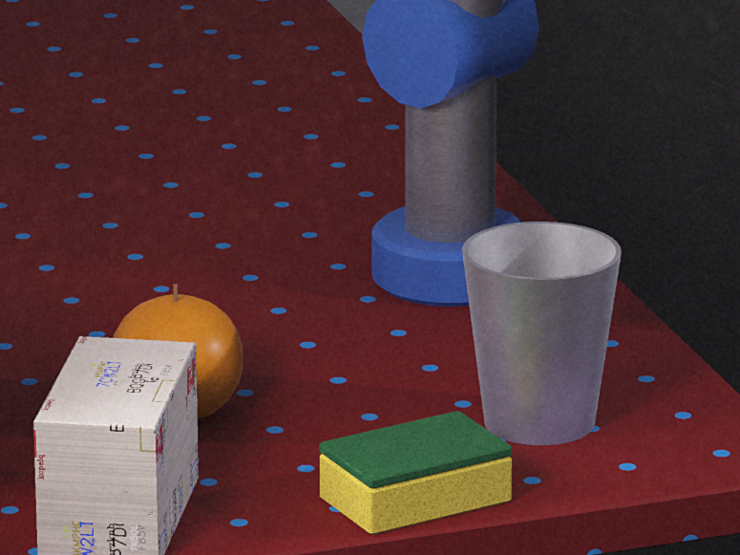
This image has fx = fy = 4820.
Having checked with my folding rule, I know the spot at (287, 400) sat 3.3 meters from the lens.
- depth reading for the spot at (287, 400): 3.3 meters
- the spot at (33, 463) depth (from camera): 3.2 meters
